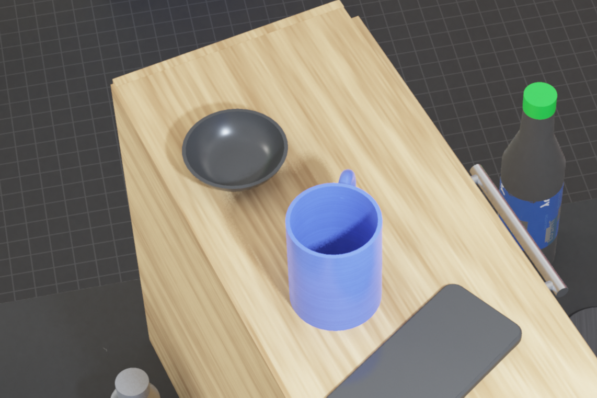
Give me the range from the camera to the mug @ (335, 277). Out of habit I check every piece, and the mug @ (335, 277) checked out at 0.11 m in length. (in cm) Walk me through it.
Physical size ≈ 11.0 cm (from the question)
Edges: (331, 183), (339, 330)
Size in the image = √((339 - 331)² + (330 - 183)²) = 147 px
Focal length ≈ 1920 px
Distance from the camera = focal length · physical size / size in the image = 1920 · 11.0 / 147 = 143.7 cm
